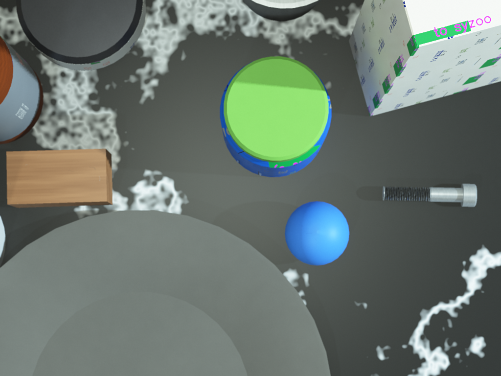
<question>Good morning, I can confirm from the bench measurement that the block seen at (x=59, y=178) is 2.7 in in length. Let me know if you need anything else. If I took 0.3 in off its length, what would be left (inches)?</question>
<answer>2.4 in</answer>
